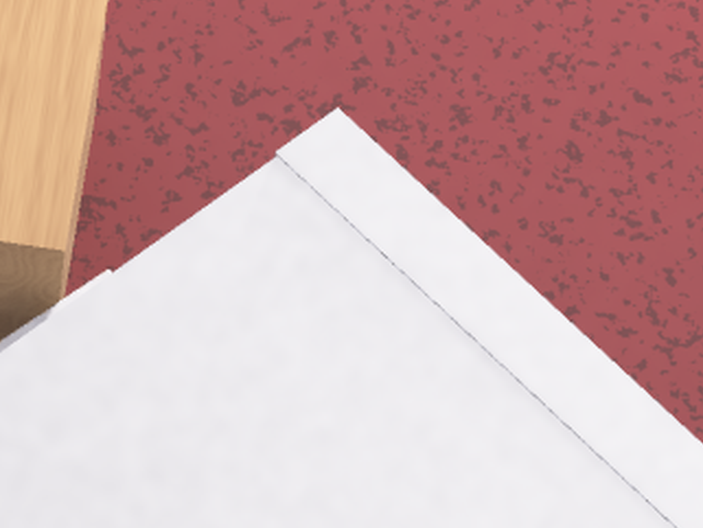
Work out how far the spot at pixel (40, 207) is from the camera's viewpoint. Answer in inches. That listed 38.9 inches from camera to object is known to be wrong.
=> Along the camera's viewing axis, the spot at pixel (40, 207) is 46.5 inches out.
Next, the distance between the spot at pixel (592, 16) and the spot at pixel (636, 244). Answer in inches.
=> The Euclidean distance from the spot at pixel (592, 16) to the spot at pixel (636, 244) measures 3 inches.
